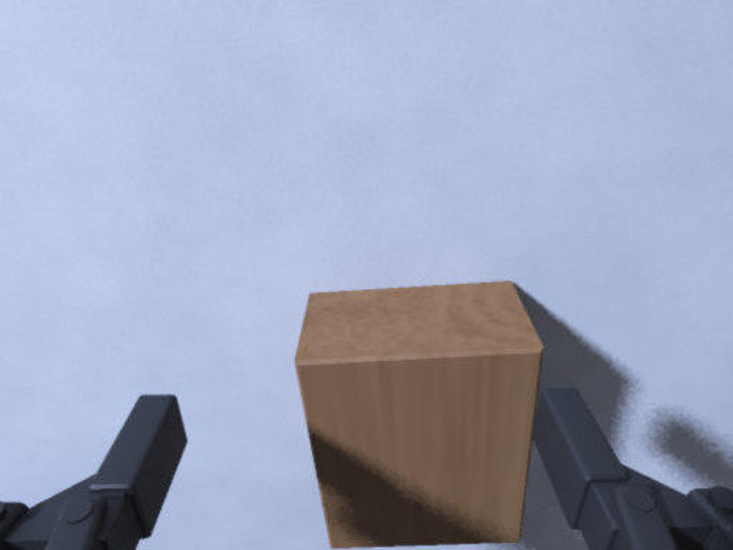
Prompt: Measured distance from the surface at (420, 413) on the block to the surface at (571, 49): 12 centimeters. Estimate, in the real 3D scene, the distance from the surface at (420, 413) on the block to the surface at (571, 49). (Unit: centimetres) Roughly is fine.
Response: 12 centimeters.

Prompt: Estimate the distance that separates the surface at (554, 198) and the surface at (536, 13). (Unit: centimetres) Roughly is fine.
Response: About 6 centimeters.

